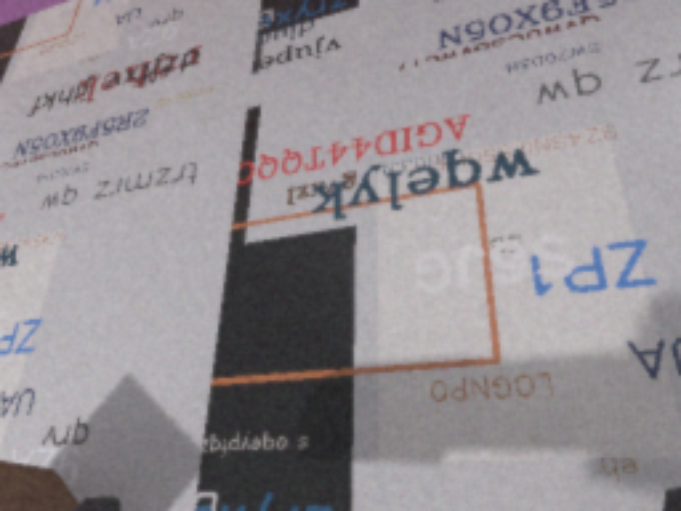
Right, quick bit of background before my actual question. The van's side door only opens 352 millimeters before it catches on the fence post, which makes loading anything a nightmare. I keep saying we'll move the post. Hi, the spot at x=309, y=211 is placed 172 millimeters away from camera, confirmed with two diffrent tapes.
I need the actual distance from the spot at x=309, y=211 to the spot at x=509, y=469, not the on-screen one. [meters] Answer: 0.099m.
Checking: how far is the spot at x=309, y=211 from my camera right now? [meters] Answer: 0.172m.
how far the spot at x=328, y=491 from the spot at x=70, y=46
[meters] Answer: 0.263m.
